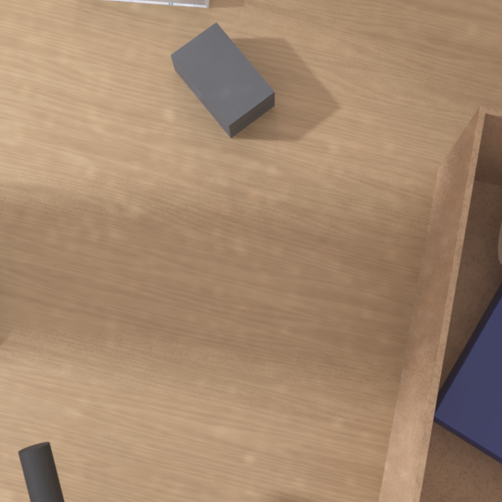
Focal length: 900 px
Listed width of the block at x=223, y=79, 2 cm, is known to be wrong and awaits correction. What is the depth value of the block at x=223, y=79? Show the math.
True size ≈ 5.5 cm
Edge pixels: (199, 99), (247, 59)
Size in pixels = √((247 − 199)² + (99 − 59)²) = 62 px
Depth = focal length × true size / size in pixels = 900 × 5.5 / 62 = 79.8 cm
